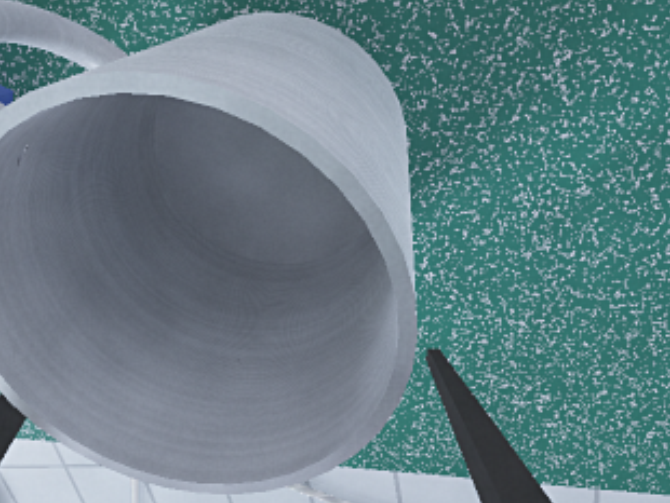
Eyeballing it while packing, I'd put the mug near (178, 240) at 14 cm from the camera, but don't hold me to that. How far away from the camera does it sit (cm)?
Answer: 18 cm.
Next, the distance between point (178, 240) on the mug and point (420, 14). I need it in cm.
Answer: 10.1 cm.
